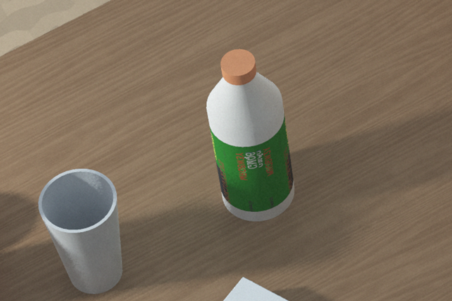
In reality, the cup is 0.06 m wide.
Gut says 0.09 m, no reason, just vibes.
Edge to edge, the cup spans 0.06 m.
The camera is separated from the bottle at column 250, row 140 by 2.13 m.
